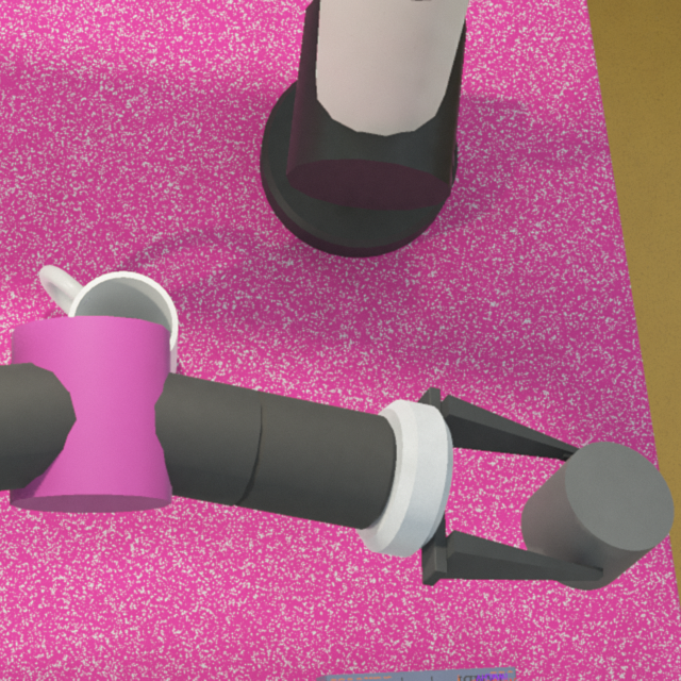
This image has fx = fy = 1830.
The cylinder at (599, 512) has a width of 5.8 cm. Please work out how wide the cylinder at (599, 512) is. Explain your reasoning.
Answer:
Actual span: about 5.8 cm (given)
Answer: 5.8 cm
